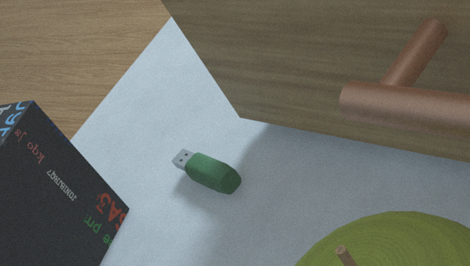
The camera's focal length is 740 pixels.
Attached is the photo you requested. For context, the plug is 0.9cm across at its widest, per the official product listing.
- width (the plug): 0.9cm
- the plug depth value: 23.7cm
